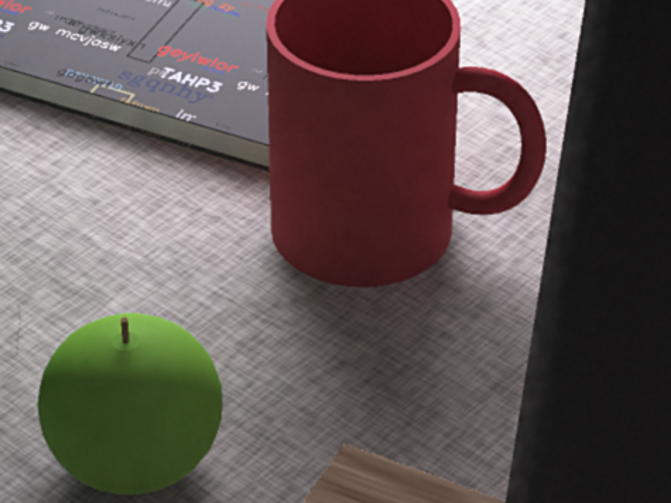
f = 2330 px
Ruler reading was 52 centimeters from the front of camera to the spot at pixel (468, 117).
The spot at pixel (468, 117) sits 52 centimeters from the camera.
